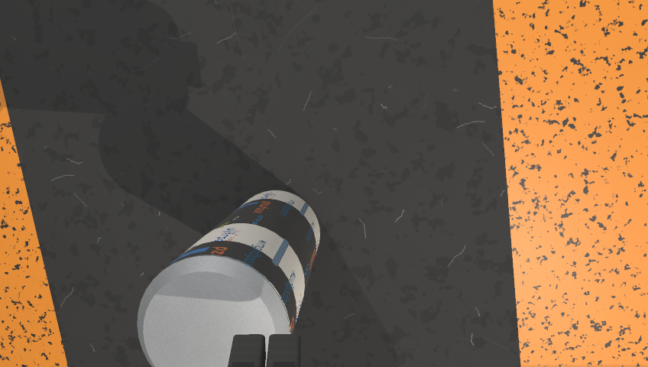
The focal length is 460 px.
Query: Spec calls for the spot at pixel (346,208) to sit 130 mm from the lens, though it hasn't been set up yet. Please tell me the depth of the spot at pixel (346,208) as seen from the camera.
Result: Approximately 278 mm.
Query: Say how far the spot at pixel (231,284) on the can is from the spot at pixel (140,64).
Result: Approximately 181 mm.
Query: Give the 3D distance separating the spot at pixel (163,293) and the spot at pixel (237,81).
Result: Approximately 155 mm.
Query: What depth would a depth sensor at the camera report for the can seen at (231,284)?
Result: Approximately 148 mm.
